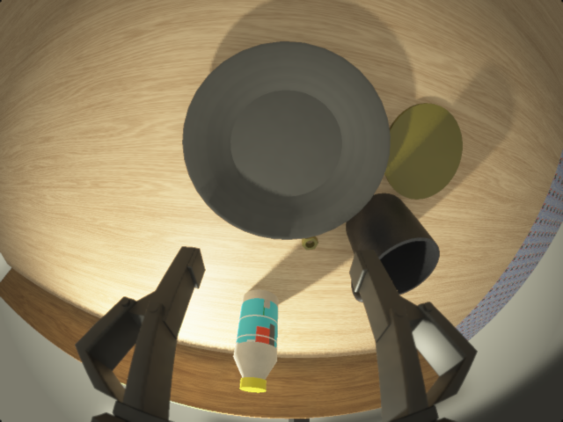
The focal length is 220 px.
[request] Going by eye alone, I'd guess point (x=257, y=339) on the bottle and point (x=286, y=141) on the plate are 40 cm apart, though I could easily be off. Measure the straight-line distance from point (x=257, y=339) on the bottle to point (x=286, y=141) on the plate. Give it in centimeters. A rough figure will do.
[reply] Approx. 22 cm
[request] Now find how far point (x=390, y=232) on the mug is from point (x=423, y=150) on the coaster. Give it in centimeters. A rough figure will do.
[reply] Approx. 10 cm
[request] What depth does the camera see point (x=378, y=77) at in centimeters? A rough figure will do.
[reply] Approx. 15 cm
